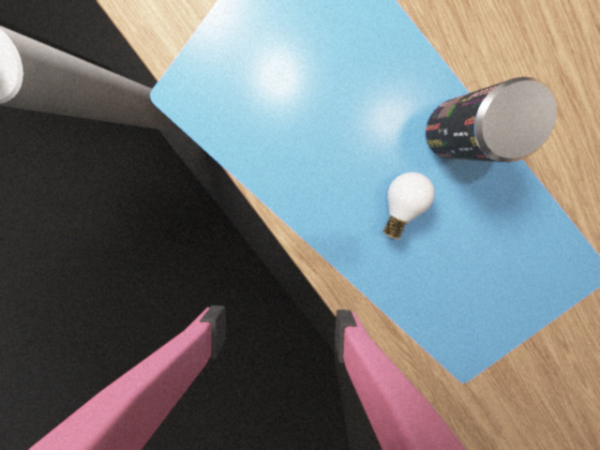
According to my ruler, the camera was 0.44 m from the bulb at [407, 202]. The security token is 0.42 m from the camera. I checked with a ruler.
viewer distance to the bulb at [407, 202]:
0.44 m
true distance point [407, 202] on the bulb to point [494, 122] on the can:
0.154 m
